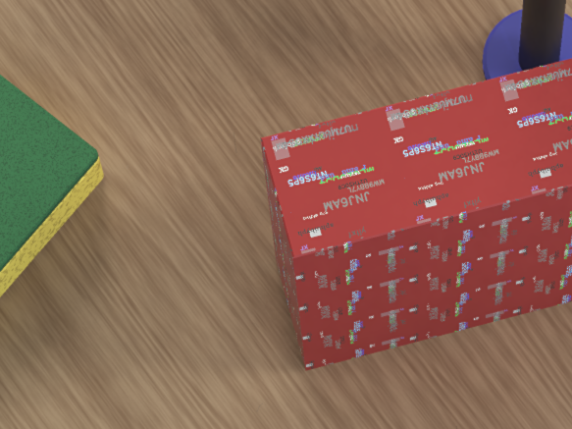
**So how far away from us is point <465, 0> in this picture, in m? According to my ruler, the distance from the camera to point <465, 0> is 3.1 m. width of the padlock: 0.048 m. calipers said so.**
3.1 m

